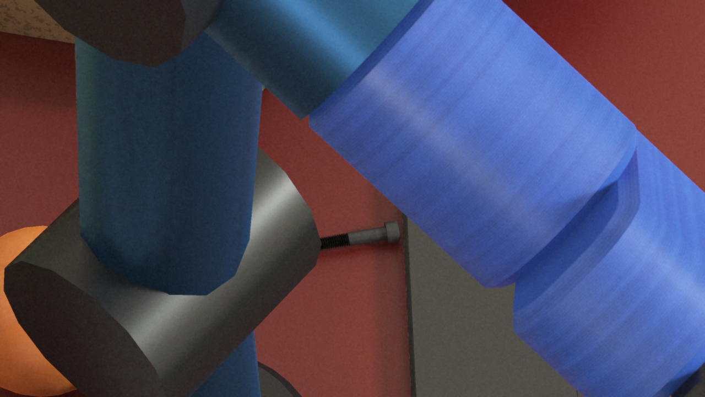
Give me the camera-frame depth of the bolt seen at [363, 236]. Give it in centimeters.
107.8 cm

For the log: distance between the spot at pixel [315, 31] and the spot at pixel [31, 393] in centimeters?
42.2 cm

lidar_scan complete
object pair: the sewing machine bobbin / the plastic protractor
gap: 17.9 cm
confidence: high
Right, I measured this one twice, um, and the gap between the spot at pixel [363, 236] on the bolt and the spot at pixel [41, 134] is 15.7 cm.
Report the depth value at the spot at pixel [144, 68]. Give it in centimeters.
73.4 cm

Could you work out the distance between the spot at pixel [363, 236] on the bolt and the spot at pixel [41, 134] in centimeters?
15.7 cm

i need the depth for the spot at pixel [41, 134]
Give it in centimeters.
112.6 cm

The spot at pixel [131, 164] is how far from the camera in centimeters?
77.9 cm

